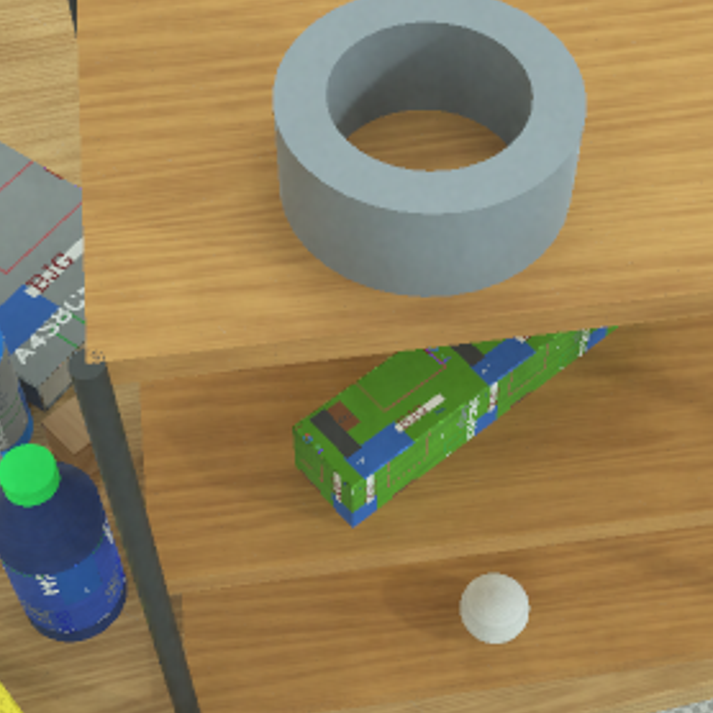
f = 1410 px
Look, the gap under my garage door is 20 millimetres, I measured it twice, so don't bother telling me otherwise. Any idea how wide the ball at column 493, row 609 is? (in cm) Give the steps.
Depth ≈ 80.3 cm
Endpoints: (460, 609), (527, 609)
Span in the image = 527 − 460 = 67 px
True span = depth × span in the image ÷ focal length = 80.3 × 67 ÷ 1410 = 3.8 cm
